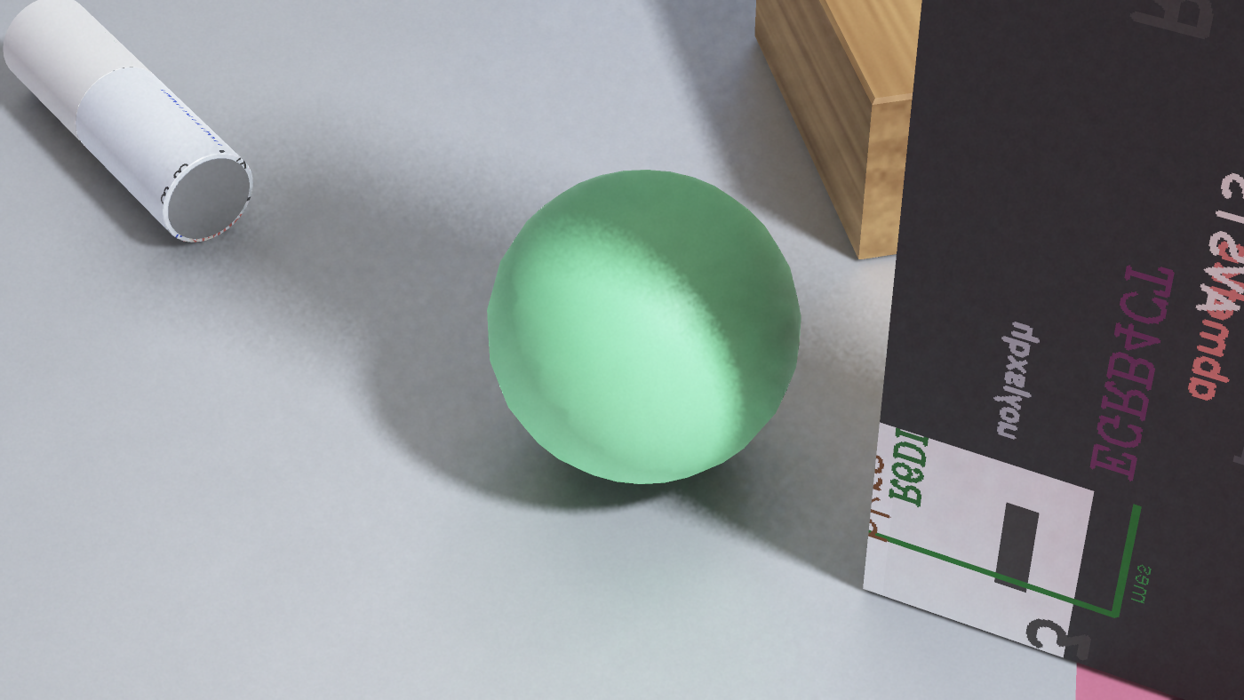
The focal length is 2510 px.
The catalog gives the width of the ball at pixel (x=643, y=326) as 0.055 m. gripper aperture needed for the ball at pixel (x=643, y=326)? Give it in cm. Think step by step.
Actual span = 5.5 cm (your figure)
No estimate is needed, so the answer is 5.5 cm.
